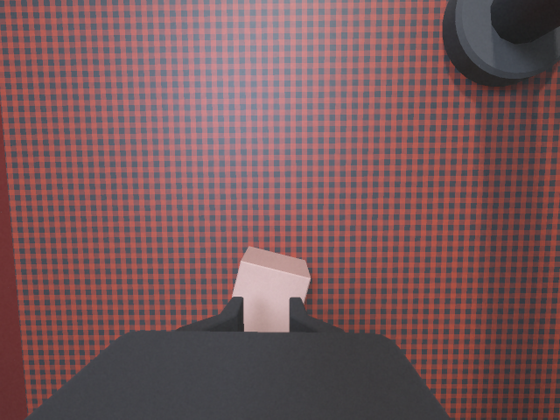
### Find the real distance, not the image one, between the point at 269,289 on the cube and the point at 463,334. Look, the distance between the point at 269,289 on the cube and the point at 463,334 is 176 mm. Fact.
Based on your figure, 176 mm.

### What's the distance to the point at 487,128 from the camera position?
227 mm from the camera.

